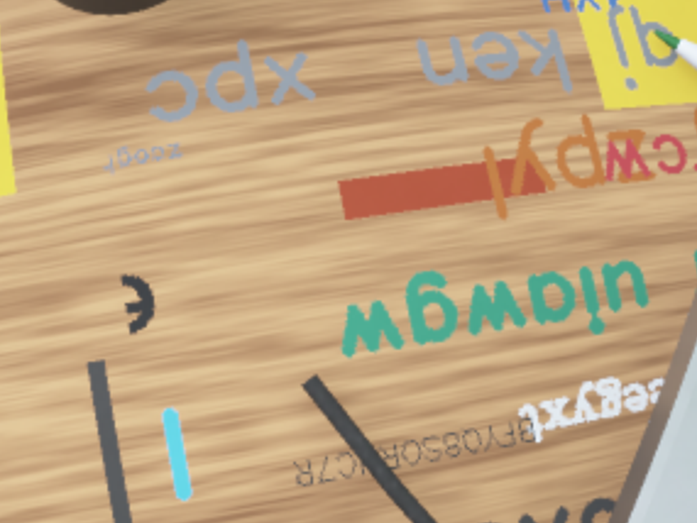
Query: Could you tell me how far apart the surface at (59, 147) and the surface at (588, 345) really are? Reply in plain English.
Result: The Euclidean distance from the surface at (59, 147) to the surface at (588, 345) measures 128 mm.
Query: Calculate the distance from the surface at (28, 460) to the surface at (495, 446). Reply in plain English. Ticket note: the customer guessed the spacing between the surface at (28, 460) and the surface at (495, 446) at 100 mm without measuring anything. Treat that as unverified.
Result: The vector from the surface at (28, 460) to the surface at (495, 446) has a length of 102 mm.
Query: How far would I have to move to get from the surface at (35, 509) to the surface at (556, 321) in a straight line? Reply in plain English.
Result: The direct distance between the surface at (35, 509) and the surface at (556, 321) works out to 123 mm.
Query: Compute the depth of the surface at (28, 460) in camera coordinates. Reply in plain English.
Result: The depth at the surface at (28, 460) is 188 mm.
